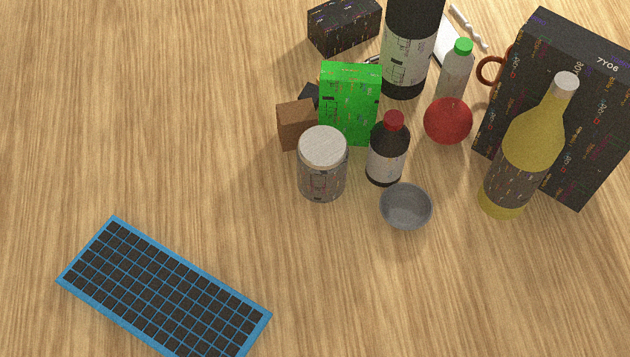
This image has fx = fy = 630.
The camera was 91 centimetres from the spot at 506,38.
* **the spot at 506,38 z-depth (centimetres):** 91
